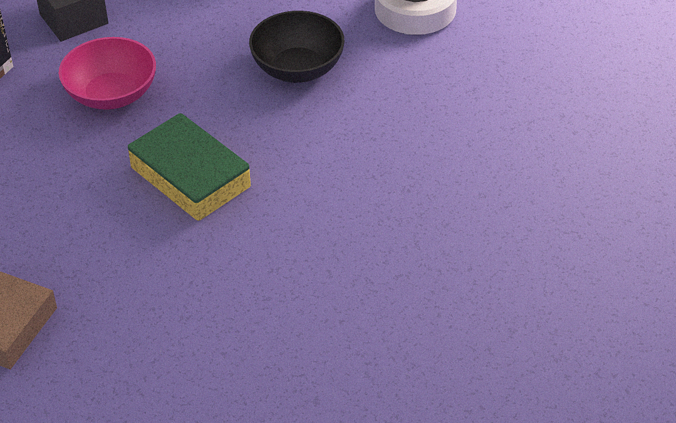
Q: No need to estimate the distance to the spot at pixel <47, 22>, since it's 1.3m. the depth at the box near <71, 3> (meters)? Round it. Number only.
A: 1.3
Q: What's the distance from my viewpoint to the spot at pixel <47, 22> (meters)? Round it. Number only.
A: 1.3
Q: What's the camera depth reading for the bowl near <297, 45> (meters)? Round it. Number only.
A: 1.3
